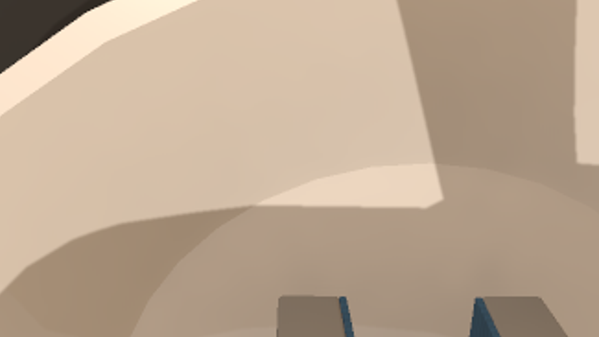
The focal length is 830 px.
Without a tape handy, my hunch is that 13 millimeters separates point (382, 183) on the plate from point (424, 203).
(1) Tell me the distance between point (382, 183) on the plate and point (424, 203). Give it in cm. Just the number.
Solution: 0.6
